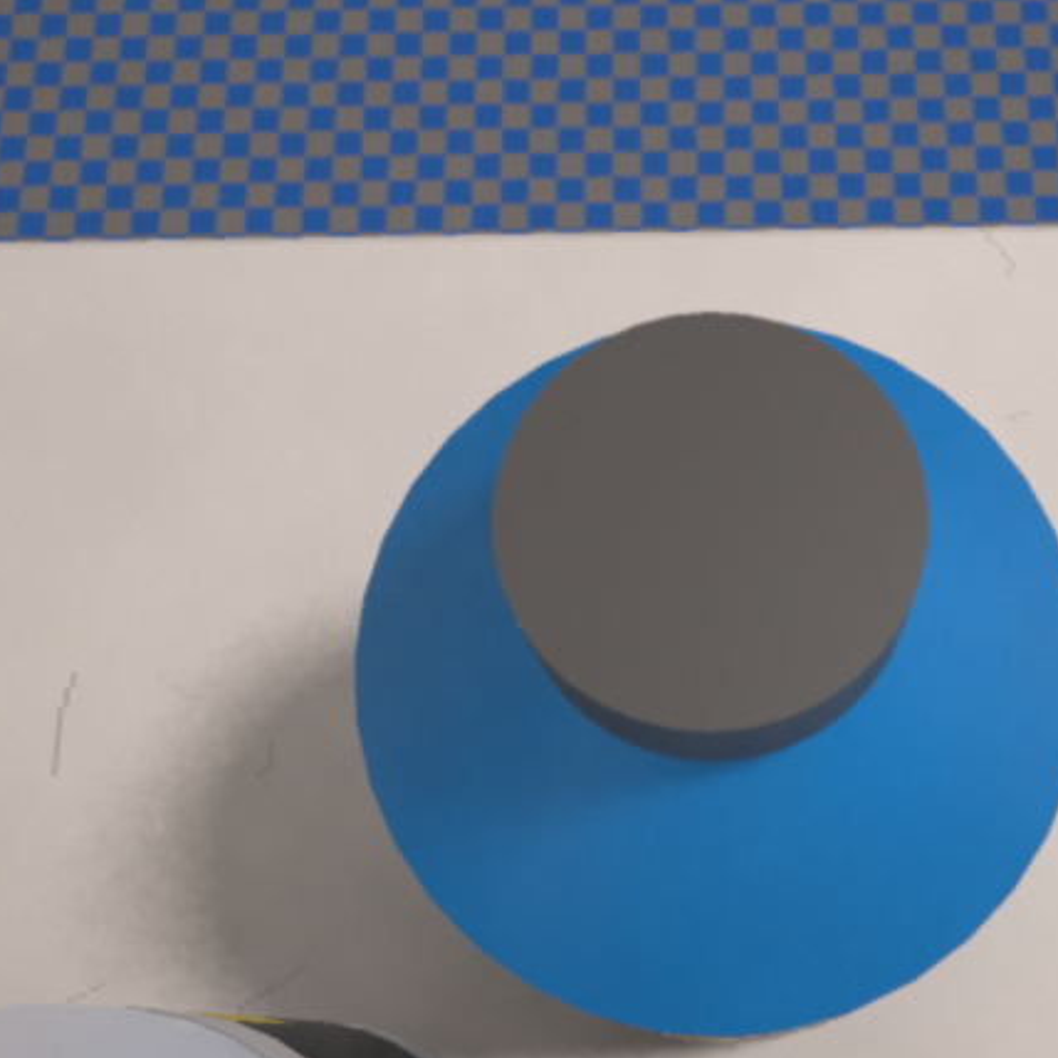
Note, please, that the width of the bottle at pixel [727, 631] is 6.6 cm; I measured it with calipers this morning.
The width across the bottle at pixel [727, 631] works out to 6.6 cm.
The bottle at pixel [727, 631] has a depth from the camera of 11.9 cm.
